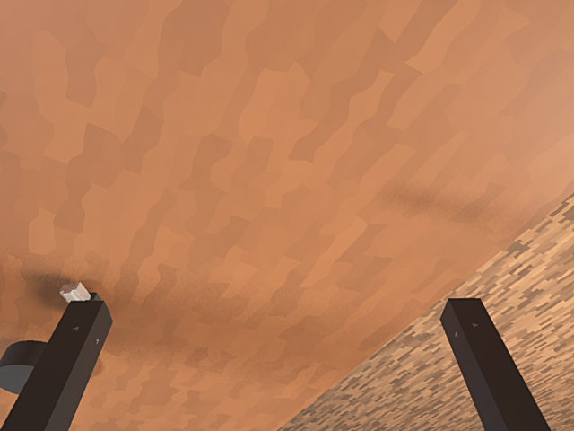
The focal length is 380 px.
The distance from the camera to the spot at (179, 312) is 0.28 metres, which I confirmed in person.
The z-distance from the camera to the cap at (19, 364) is 0.278 metres.
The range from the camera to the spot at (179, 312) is 0.28 metres.
